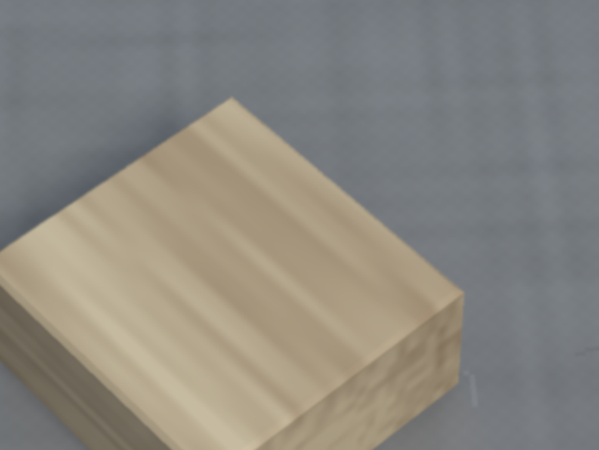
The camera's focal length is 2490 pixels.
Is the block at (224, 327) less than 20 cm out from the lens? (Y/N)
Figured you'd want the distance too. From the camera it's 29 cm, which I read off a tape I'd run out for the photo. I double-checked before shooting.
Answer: N
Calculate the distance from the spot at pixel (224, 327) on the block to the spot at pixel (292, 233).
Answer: Straight line: 1.6 cm.
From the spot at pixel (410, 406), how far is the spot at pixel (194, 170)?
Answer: It comes to 3.9 cm.
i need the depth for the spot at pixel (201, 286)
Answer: It's 29.4 cm away.
